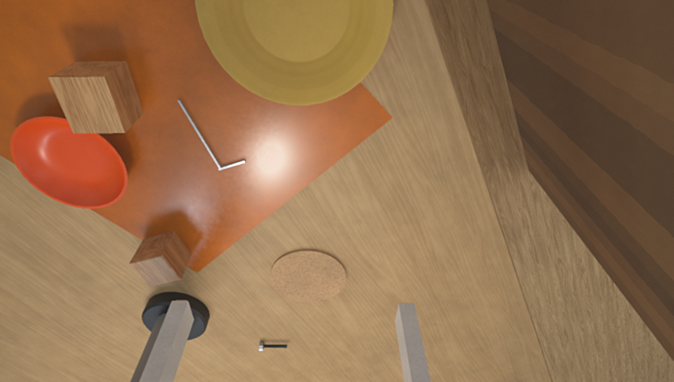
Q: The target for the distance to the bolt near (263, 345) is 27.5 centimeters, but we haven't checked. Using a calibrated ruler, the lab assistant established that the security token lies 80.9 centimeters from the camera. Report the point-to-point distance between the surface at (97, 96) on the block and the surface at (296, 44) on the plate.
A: Roughly 17.5 centimeters
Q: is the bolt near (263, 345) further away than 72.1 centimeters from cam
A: No
